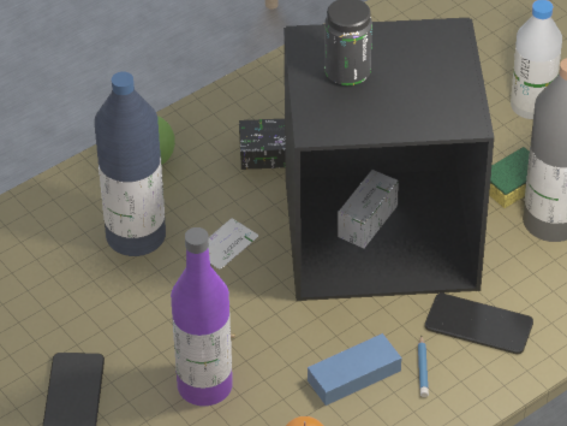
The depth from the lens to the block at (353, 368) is 9.4 feet.
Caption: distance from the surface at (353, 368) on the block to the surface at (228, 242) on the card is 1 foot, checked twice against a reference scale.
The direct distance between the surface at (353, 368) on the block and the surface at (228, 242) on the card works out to 1 foot.
